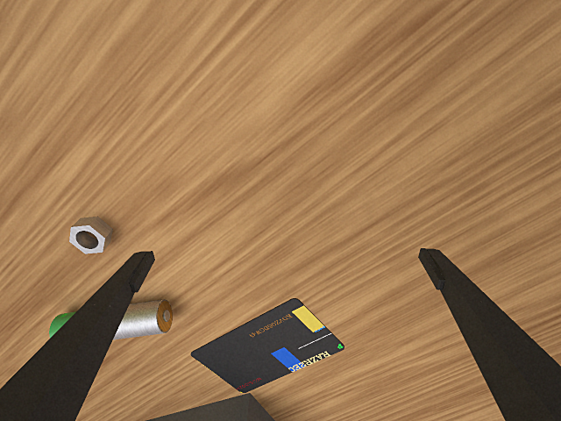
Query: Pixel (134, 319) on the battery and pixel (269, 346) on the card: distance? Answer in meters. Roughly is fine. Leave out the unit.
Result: 0.08
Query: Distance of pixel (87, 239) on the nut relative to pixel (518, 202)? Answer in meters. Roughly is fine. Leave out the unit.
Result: 0.21
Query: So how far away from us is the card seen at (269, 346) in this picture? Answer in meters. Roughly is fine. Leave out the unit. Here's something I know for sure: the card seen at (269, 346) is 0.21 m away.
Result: 0.21
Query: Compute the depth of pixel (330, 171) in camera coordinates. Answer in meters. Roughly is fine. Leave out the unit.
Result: 0.15
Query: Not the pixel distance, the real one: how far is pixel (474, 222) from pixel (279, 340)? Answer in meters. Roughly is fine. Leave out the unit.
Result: 0.13
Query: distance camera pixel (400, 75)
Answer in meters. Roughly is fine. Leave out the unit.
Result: 0.13
